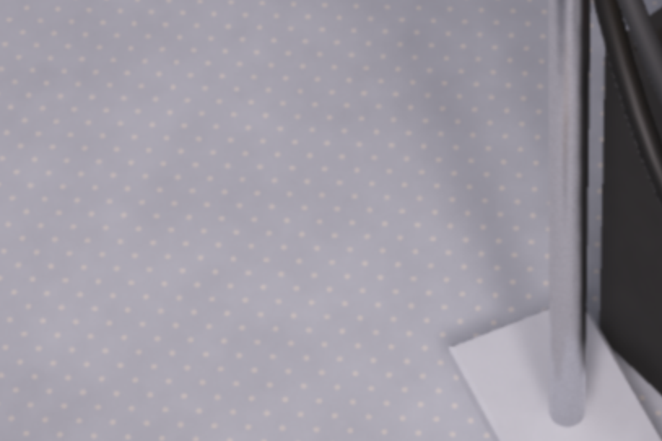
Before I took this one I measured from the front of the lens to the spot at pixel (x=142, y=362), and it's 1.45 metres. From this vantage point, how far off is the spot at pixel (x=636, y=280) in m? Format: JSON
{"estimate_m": 1.39}

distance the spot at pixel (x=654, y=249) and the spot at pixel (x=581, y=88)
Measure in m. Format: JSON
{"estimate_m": 0.14}

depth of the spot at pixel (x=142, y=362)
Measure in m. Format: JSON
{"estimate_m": 1.45}

